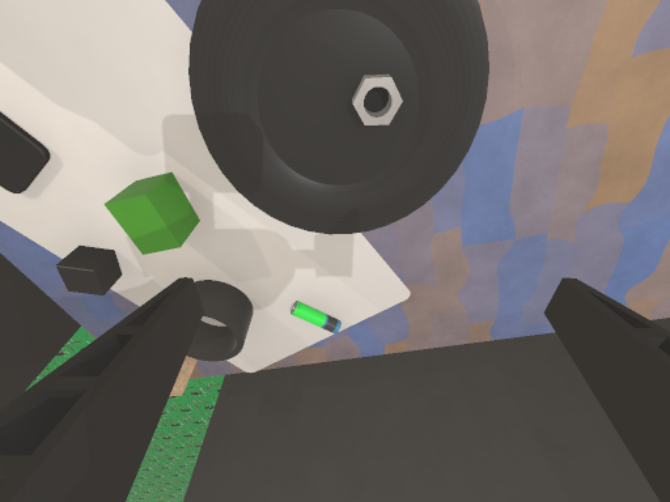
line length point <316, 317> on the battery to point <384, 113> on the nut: 0.24 m
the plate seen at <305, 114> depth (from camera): 0.24 m
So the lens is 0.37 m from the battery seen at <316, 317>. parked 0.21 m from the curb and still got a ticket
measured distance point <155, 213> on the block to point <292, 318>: 0.21 m
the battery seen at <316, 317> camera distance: 0.37 m
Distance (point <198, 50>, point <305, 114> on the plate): 0.08 m
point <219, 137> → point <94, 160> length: 0.13 m
